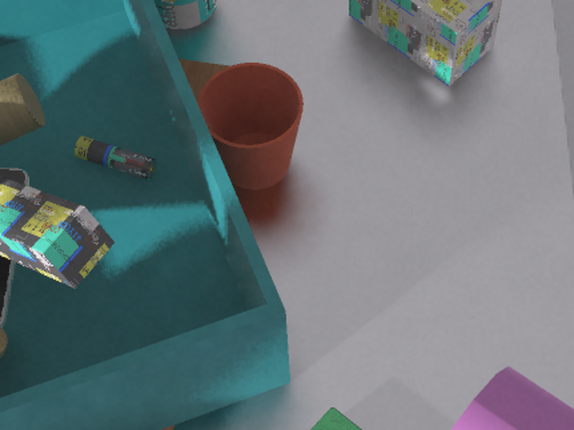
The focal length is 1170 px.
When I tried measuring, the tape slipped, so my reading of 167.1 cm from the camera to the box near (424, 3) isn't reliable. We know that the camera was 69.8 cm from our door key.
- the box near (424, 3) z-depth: 97.5 cm
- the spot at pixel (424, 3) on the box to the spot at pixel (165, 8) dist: 22.6 cm
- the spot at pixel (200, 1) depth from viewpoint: 103.4 cm
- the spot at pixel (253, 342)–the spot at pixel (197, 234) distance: 16.9 cm
